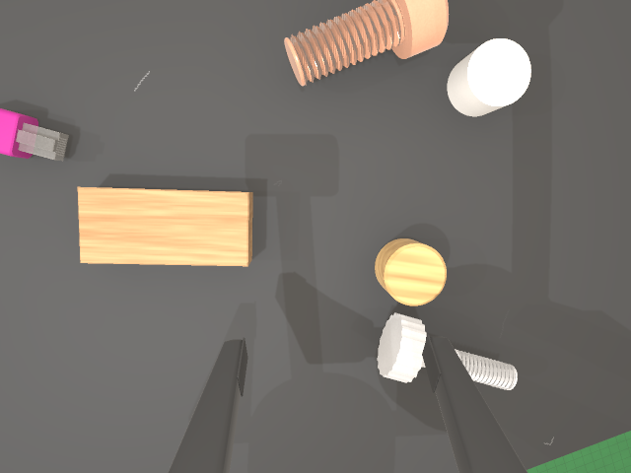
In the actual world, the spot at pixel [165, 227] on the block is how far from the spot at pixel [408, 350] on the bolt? 11.4 centimeters
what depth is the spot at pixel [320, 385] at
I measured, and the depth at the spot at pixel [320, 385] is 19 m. I think there's been a mix-up: it looks like 19.1 centimeters, not 19 m.
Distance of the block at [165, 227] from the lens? 16.1 centimeters
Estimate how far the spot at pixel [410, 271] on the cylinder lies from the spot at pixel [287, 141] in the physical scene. 8 centimeters
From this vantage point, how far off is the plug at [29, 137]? 15.9 centimeters
